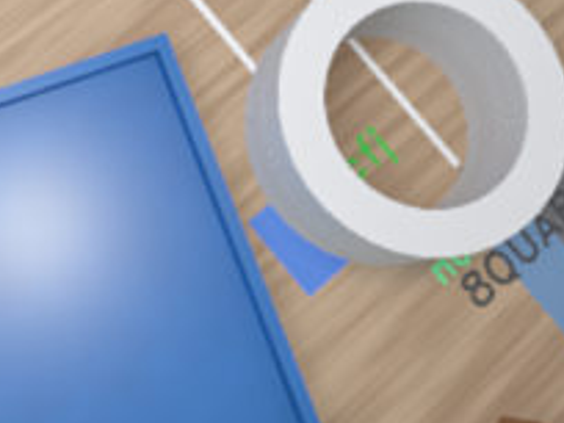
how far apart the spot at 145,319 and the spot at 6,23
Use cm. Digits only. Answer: 12.5
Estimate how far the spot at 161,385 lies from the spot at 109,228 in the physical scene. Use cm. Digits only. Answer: 6.1
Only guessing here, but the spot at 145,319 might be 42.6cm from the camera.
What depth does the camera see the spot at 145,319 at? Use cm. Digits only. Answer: 39.5
